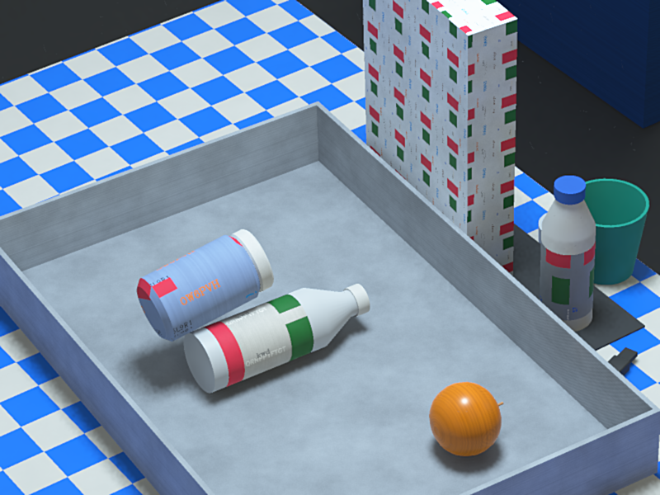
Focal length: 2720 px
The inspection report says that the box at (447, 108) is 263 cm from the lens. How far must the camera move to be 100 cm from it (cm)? 163 cm
